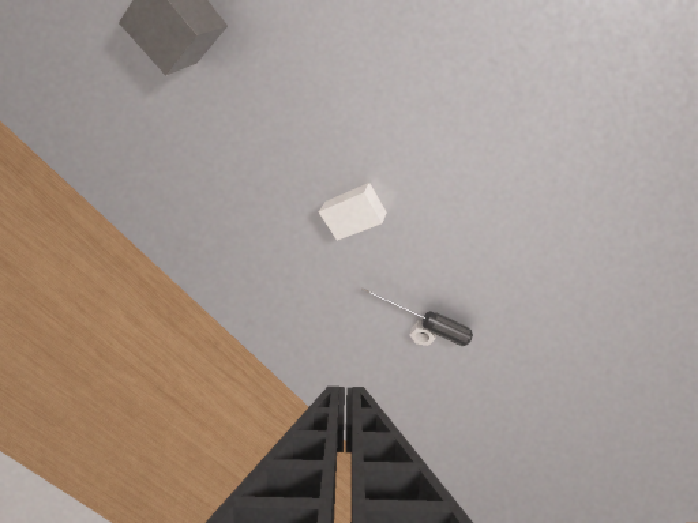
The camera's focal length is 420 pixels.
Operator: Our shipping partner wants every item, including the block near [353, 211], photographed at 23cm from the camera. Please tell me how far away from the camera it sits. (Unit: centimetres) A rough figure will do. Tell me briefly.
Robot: That's 41cm.
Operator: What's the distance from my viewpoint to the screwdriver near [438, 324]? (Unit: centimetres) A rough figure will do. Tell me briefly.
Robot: Maybe 47cm.
